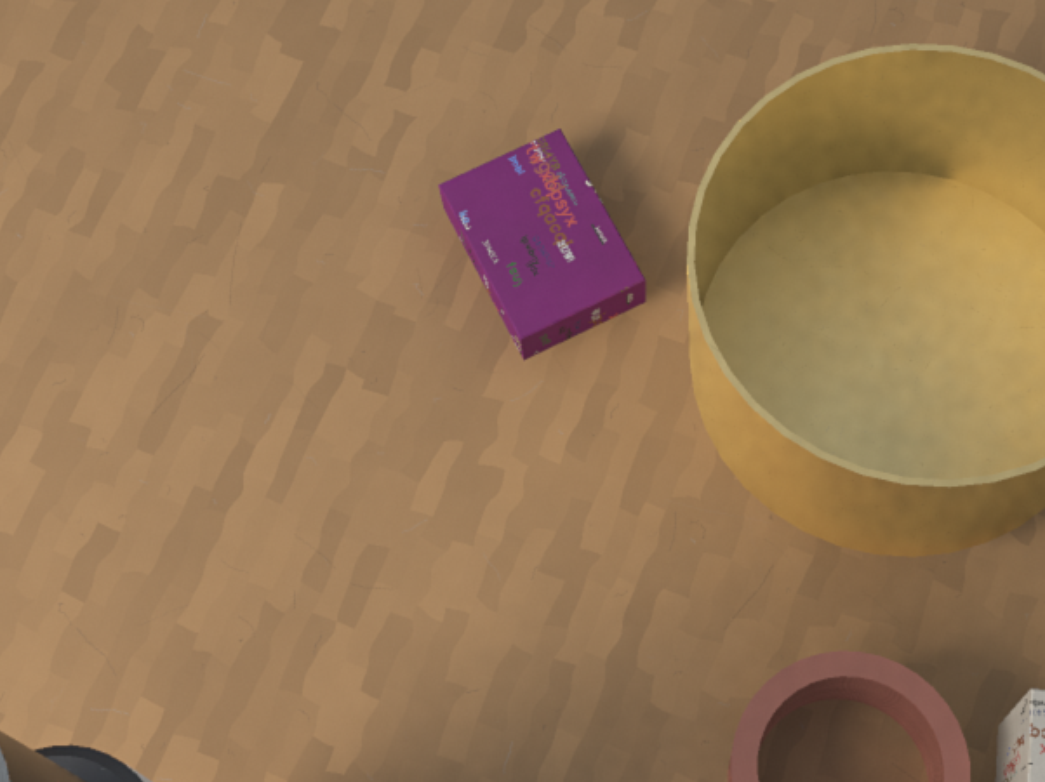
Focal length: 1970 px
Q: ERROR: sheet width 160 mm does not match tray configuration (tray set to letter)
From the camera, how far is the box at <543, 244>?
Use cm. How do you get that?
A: Physical size ≈ 6.6 cm
Edge pixels: (481, 275), (605, 209)
Size in the image = sqrt((605 - 481)^2 + (275 - 209)^2) = 140 px
Distance = focal length * physical size / size in the image = 1970 * 6.6 / 140 = 92.9 cm
